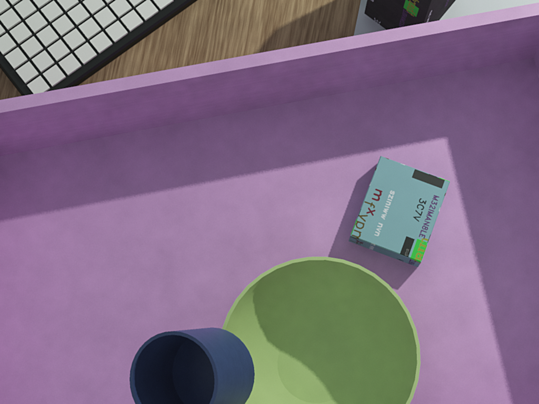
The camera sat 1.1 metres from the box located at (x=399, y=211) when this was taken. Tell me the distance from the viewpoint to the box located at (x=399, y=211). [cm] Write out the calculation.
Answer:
Depth ~ 110.0 cm (your figure)
There's nothing to calculate: the depth is 110.0 cm.
